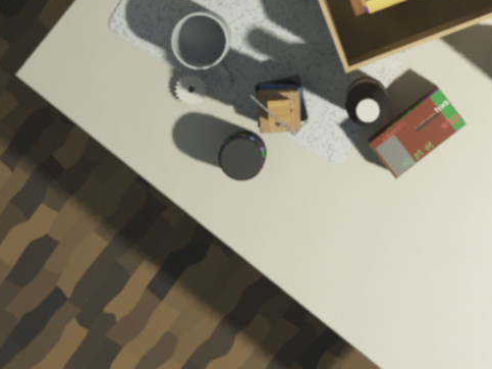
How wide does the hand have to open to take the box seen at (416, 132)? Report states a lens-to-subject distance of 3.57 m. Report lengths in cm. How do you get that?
Distance from the camera ≈ 357.0 cm (from the question)
Edges: (401, 112), (431, 151)
Apparent size = √((431 − 401)² + (151 − 112)²) = 49 px
Focal length ≈ 2250 px
True size = distance from the camera × apparent size / focal length = 357.0 × 49 / 2250 = 7.8 cm
